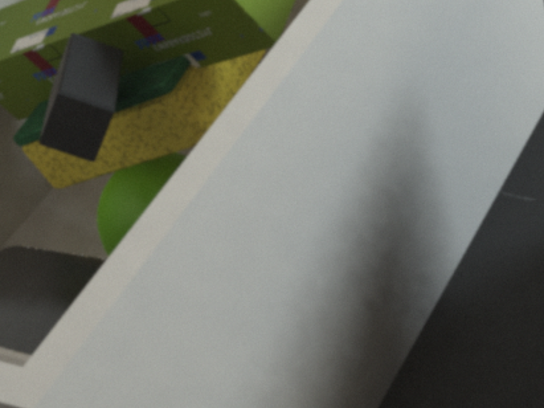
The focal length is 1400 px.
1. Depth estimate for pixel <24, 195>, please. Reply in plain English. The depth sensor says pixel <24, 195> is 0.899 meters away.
Relative to the camera, pixel <24, 195> sits at a depth of 0.899 meters.
